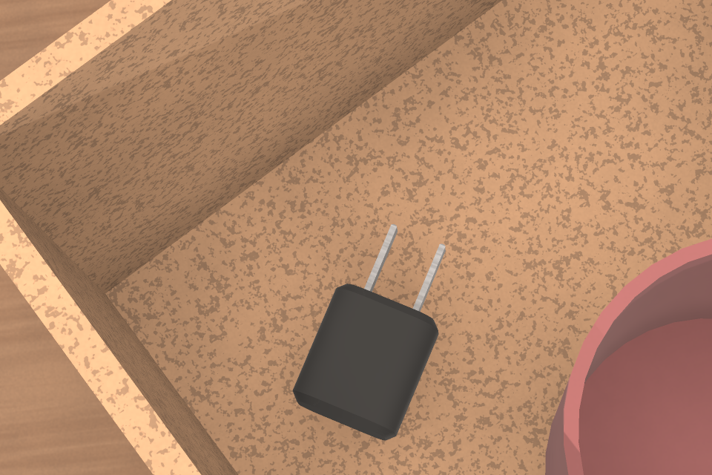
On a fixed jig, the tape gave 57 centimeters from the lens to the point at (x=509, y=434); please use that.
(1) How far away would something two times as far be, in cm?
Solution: 114 cm
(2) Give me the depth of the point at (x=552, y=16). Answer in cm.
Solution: 58.8 cm
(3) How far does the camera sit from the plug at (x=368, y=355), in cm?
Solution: 55.4 cm
